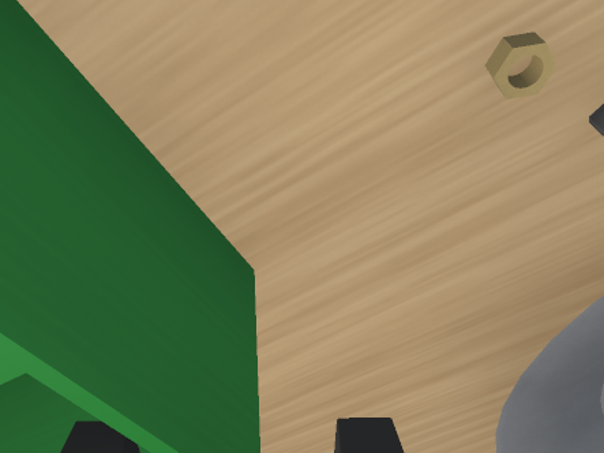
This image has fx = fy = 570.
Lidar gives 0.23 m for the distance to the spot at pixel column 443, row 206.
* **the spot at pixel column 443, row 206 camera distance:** 0.23 m.
